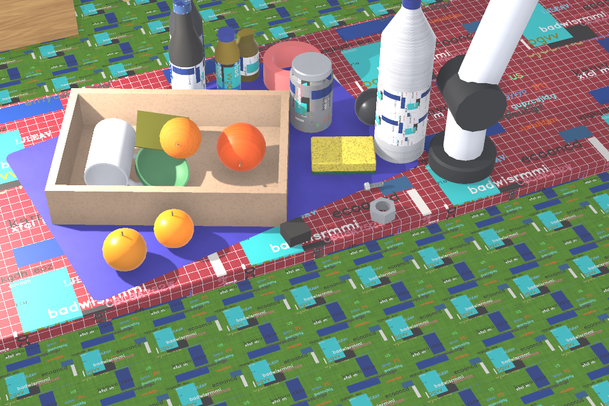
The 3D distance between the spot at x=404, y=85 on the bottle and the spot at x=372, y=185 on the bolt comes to 0.18 meters.
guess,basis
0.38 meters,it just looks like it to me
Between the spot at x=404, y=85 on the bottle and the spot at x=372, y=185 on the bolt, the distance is 0.18 meters.
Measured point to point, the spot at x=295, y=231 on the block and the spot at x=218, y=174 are 0.2 meters apart.
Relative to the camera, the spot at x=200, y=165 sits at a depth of 1.85 meters.
